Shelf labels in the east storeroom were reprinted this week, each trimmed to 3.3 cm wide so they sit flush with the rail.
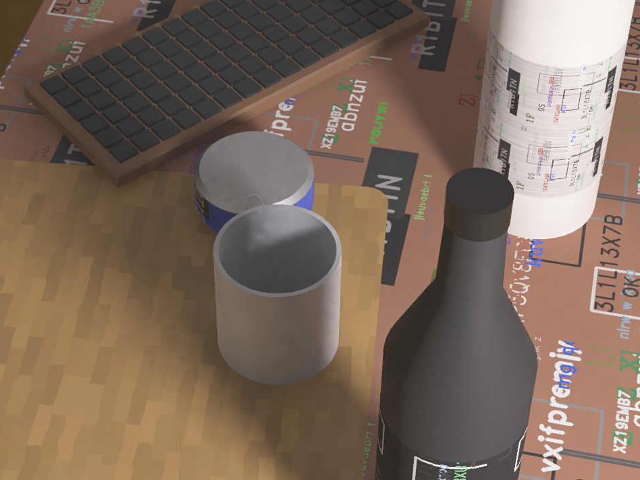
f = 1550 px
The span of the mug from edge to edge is 8 cm.
